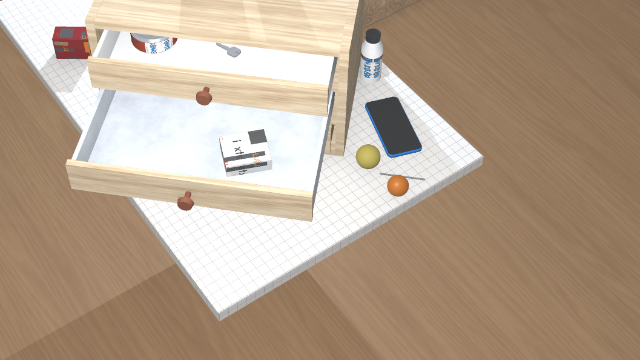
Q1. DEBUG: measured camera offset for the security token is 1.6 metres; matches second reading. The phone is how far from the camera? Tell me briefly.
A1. Its depth is about 1.98 metres.

